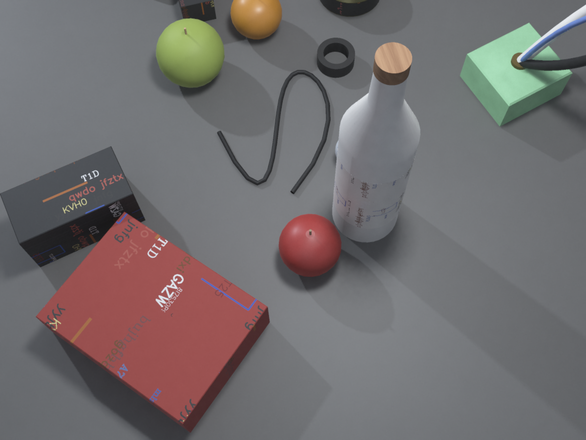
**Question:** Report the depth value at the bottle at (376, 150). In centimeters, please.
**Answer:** approximately 68.8 centimeters

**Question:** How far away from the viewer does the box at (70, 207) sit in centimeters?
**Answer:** approximately 81.2 centimeters

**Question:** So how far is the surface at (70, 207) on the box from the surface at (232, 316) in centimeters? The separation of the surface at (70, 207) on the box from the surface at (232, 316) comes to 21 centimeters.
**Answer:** 21 centimeters

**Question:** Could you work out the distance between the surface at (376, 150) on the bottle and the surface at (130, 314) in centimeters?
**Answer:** approximately 30 centimeters

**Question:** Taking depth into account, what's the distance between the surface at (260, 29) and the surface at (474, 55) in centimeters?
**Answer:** approximately 26.1 centimeters

